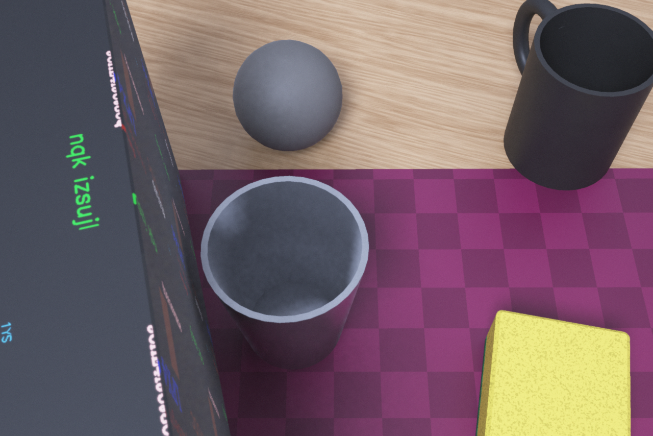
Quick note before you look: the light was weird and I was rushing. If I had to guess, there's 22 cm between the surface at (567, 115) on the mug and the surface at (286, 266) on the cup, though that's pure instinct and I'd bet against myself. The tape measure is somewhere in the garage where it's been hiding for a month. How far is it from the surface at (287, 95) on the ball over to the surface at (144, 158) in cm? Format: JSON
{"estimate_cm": 17.8}

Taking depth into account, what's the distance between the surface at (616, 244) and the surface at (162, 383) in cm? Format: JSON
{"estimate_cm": 33.2}

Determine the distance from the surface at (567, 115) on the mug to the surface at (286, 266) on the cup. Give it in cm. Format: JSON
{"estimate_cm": 17.1}

